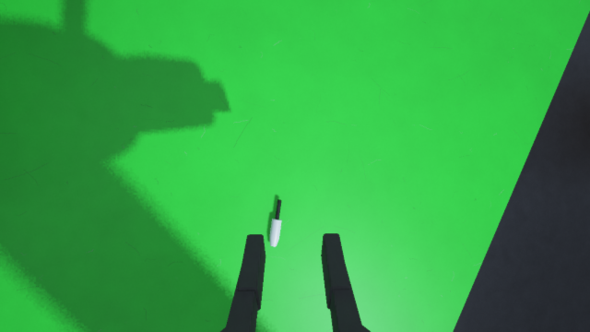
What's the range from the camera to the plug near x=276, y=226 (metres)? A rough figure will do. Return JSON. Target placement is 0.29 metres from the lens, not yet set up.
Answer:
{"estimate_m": 0.21}
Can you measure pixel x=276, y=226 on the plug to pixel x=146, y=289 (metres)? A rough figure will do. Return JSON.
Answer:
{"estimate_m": 0.12}
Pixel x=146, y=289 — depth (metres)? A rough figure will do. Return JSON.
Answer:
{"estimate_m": 0.2}
